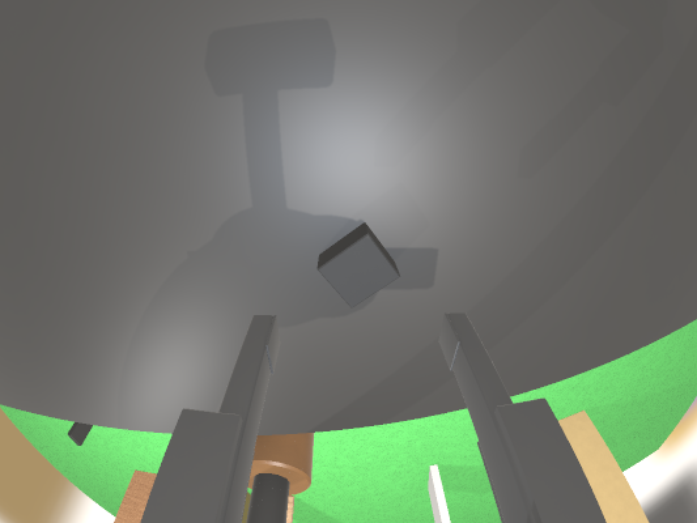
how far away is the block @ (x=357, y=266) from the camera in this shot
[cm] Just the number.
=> 17.7
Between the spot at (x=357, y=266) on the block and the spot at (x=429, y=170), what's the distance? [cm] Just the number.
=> 7.2
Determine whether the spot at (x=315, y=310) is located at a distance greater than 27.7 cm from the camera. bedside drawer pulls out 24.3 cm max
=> no
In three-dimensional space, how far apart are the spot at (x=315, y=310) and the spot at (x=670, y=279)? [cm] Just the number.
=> 38.4
